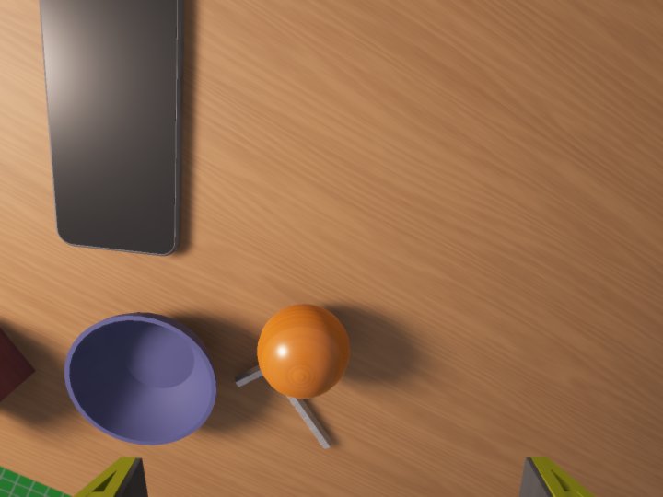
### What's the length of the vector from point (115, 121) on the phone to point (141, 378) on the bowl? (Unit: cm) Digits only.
17.3

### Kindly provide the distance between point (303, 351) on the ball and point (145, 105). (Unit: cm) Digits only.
16.3

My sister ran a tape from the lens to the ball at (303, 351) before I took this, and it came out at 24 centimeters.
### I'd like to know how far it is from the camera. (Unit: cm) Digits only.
24

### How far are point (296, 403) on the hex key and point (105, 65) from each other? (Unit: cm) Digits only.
23.9

